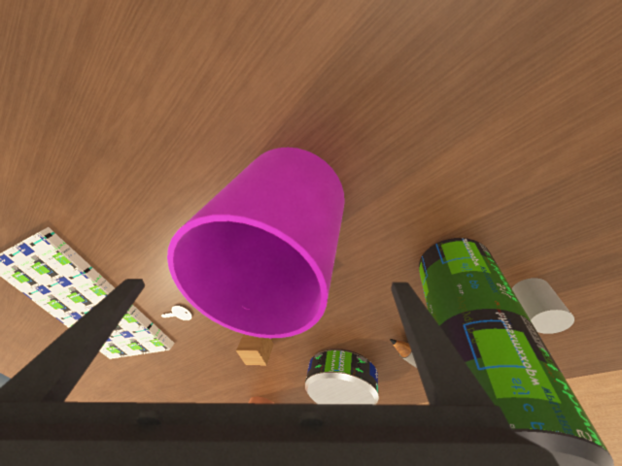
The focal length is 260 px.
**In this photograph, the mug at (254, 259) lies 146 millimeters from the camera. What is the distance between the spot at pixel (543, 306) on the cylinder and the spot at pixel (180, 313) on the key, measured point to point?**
262 millimeters.

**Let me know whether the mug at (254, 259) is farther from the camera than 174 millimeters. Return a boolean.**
False

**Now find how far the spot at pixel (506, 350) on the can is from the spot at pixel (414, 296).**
49 millimeters.

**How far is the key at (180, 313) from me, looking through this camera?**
239 millimeters.

